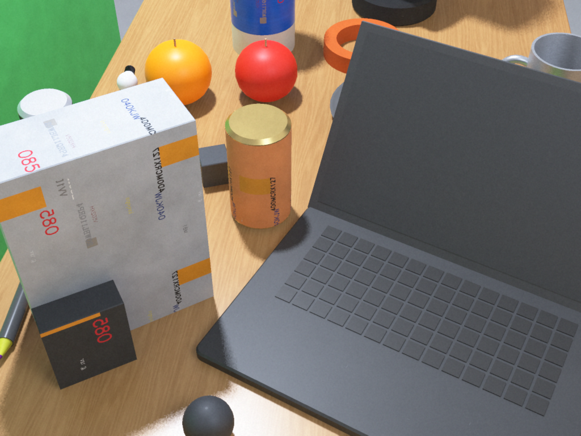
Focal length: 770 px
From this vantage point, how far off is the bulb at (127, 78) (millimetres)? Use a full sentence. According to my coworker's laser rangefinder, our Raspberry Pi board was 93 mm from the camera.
The bulb at (127, 78) has a depth from the camera of 980 mm.
